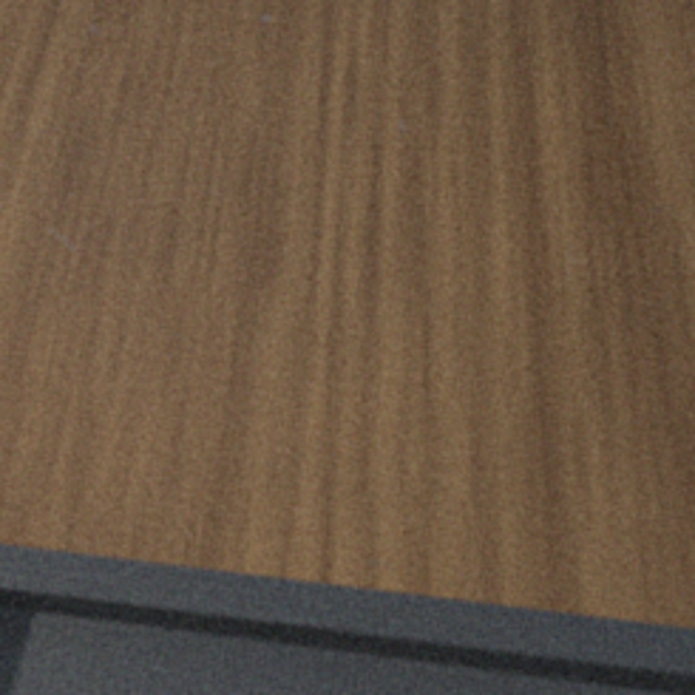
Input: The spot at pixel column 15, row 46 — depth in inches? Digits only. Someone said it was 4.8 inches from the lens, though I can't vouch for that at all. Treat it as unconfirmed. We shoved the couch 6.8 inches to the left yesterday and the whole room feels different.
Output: 10.6
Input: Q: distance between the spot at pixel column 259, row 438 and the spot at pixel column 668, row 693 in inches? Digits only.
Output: 3.4
